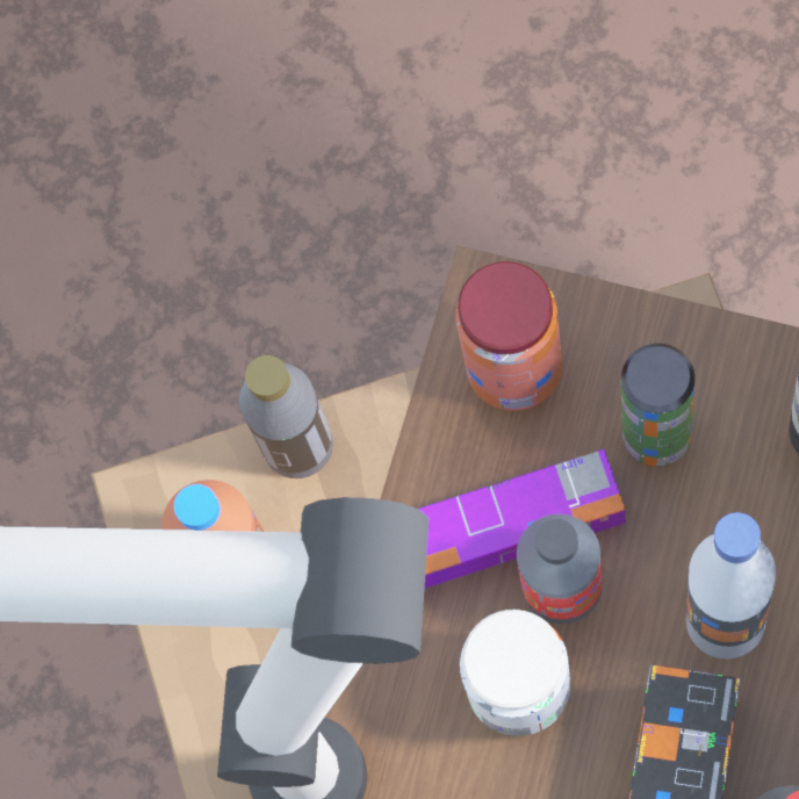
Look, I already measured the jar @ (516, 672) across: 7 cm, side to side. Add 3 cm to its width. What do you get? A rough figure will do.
That would be 10 cm.

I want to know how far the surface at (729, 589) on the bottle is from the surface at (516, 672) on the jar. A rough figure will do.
16 cm

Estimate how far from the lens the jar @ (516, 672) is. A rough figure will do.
Depth: 157 cm.

